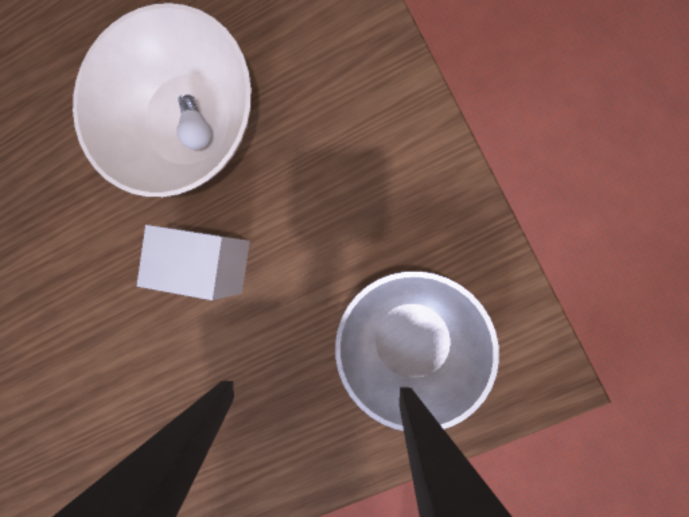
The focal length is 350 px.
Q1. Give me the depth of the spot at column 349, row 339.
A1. 22.9 centimetres.

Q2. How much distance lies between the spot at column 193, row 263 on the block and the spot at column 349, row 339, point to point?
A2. 11 centimetres.

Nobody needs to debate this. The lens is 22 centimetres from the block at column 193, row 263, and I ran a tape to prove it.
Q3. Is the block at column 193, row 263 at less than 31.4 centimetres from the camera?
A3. Yes.

